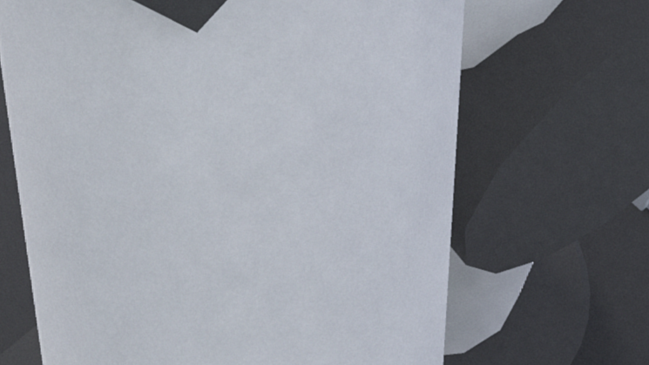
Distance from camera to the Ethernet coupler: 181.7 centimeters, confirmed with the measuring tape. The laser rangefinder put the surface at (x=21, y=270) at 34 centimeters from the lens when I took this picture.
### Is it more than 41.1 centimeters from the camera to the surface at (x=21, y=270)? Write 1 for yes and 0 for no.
0

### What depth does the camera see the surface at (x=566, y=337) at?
30.9 centimeters

